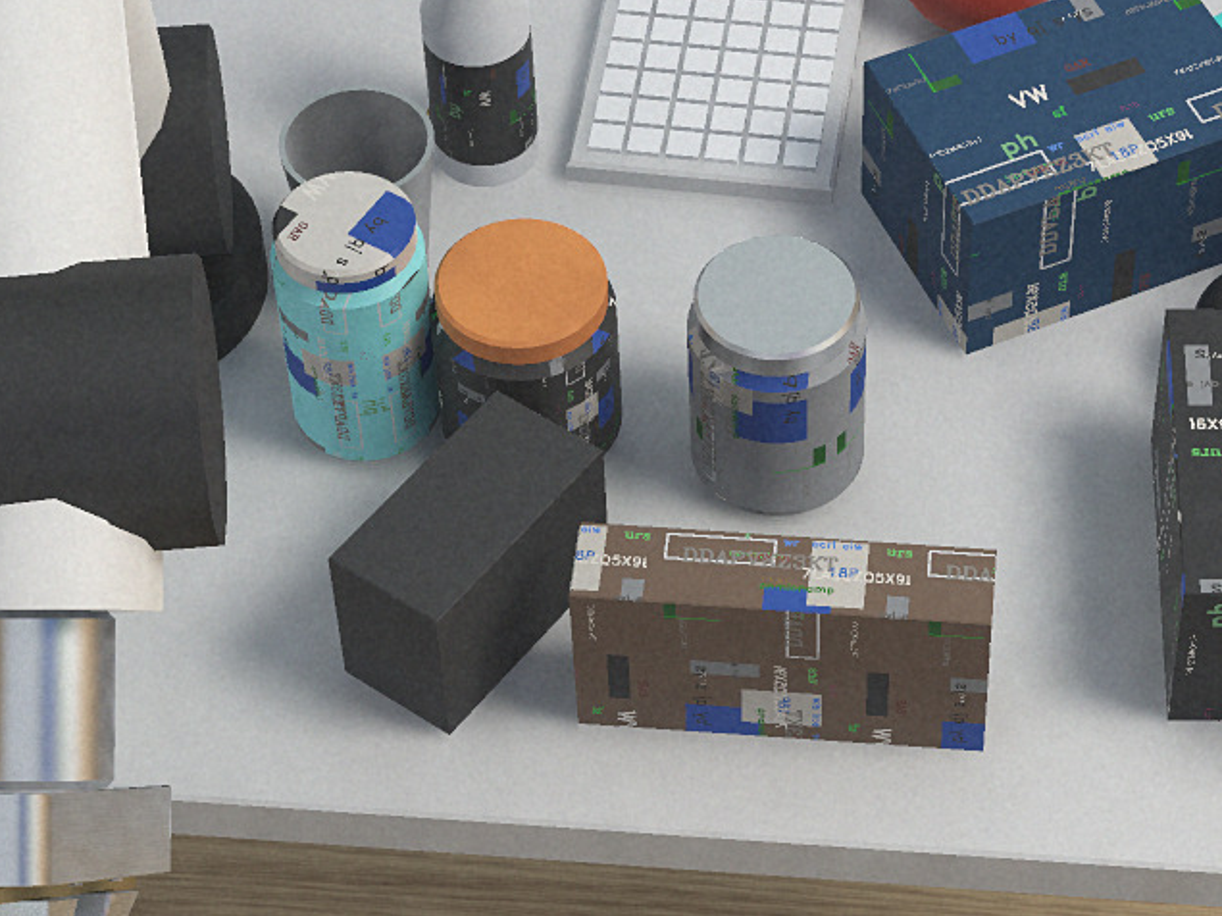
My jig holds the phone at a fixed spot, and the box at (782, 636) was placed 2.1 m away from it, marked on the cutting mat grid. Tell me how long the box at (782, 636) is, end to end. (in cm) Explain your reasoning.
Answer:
Distance from the camera = 210.0 cm (your figure)
Edge pixels: (571, 622), (988, 650)
Size in the image = √((988 - 571)² + (650 - 622)²) = 418 px
Focal length ≈ 3890 px
True size = distance from the camera × size in the image / focal length = 210.0 × 418 / 3890 = 22.6 cm
